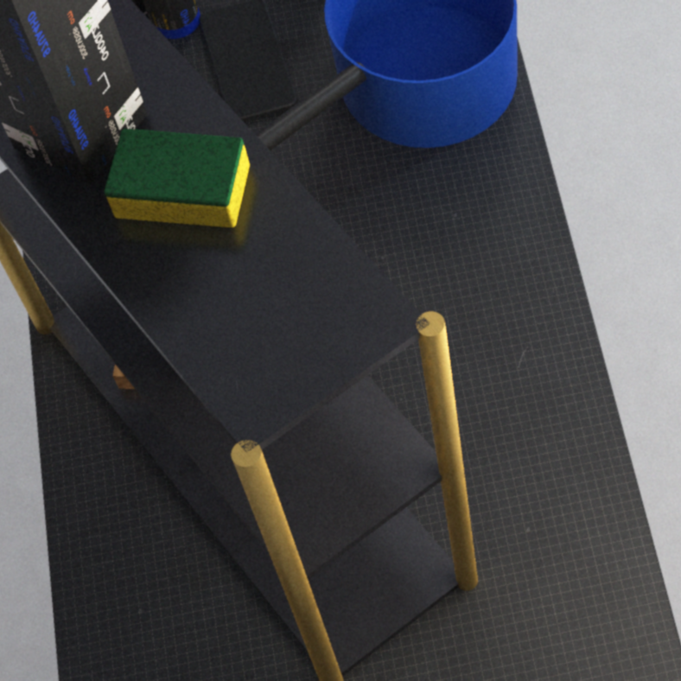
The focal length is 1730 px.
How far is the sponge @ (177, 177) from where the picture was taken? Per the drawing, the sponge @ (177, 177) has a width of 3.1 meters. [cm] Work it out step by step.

3.1 meters can't be right, so I'll go by the picture.
Real span ≈ 6.5 cm
Opposite edges: (173, 222), (180, 133)
Span in the image = sqrt((180 - 173)^2 + (222 - 133)^2) = 89 px
Depth = focal length * real span / span in the image = 1730 * 6.5 / 89 = 126.3 cm
